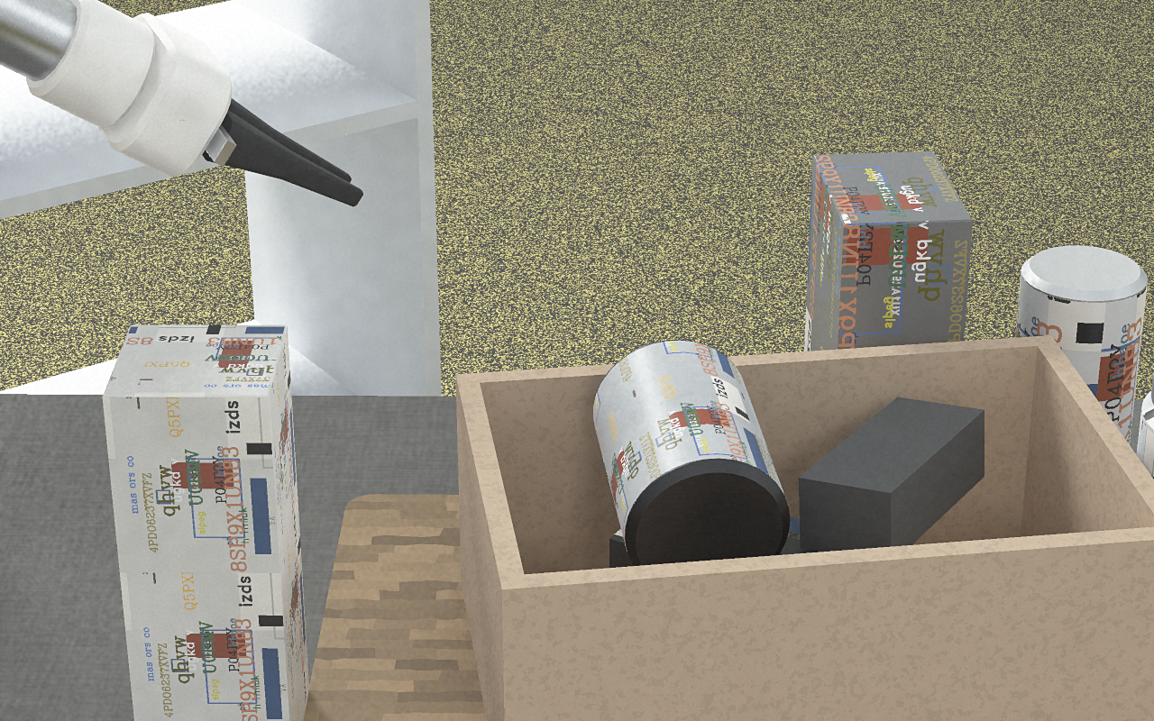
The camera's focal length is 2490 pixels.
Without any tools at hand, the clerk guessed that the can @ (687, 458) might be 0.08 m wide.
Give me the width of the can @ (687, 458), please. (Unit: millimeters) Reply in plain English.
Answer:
Around 72 millimeters, I'd say.
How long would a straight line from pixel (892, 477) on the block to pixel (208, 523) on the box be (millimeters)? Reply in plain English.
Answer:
About 307 millimeters apart.
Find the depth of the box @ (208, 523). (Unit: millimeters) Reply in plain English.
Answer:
1061 millimeters.
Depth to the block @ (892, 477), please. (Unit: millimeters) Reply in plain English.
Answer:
1126 millimeters from the camera.
